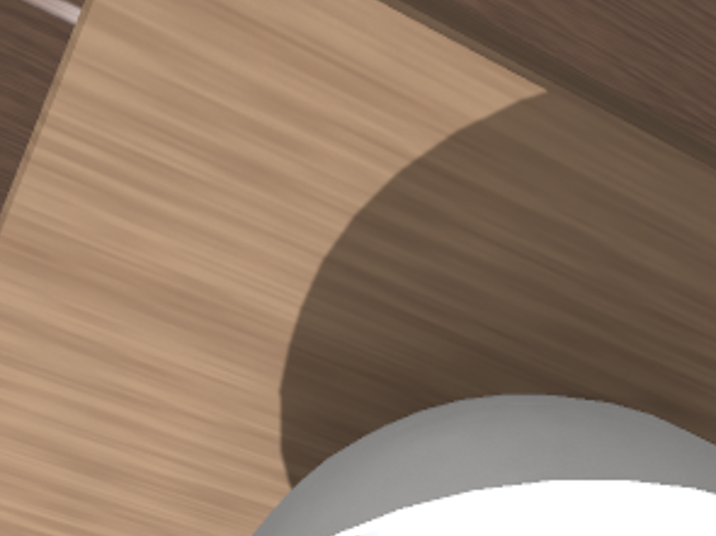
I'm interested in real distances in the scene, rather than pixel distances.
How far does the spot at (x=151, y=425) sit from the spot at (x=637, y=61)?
About 0.876 m
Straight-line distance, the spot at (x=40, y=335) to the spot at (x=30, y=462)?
About 0.054 m
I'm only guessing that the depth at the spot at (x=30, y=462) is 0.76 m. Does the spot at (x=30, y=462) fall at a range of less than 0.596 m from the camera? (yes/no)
Yes
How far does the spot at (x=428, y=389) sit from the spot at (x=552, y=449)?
About 0.078 m
